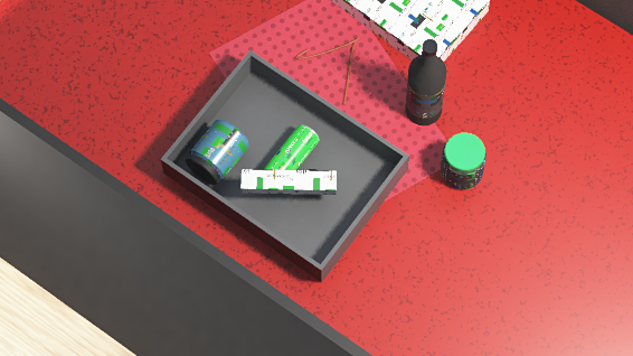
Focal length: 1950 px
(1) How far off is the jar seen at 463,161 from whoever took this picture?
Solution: 3.88 metres
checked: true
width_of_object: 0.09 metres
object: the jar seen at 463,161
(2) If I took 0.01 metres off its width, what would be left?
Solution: 0.08 metres
